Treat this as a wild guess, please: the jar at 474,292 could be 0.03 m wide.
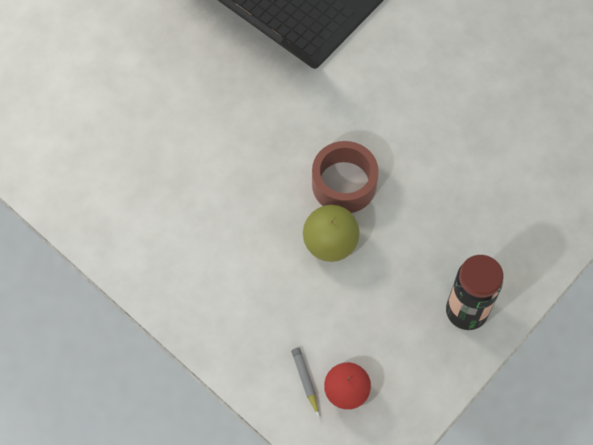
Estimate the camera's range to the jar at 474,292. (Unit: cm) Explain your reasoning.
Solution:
Real size ≈ 5.9 cm
Endpoints: (454, 283), (494, 301)
Size in the image = √((494 − 454)² + (301 − 283)²) = 44 px
Focal length ≈ 1070 px
Depth = focal length × real size ÷ size in the image = 1070 × 5.9 ÷ 44 = 143.5 cm
